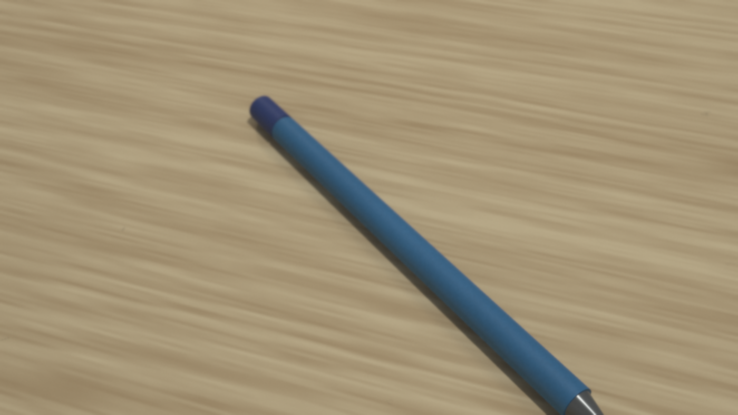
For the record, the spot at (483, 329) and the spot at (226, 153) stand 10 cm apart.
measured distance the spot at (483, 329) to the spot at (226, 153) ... 10 cm.
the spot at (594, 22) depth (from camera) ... 30 cm.
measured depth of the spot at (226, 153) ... 25 cm.
